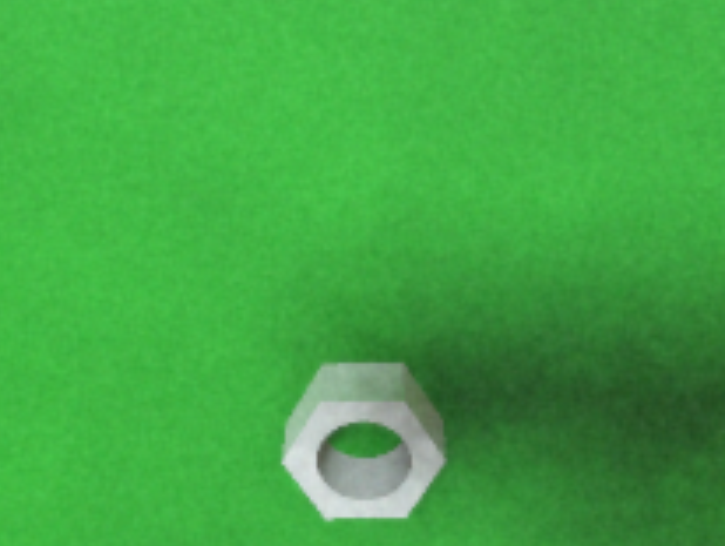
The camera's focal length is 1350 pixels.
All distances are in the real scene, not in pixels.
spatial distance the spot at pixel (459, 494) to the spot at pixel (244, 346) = 39 millimeters.
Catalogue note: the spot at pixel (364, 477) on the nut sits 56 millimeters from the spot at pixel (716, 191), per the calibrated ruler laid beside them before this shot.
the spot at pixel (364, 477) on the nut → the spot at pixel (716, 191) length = 56 millimeters.
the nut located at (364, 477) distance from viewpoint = 175 millimeters.
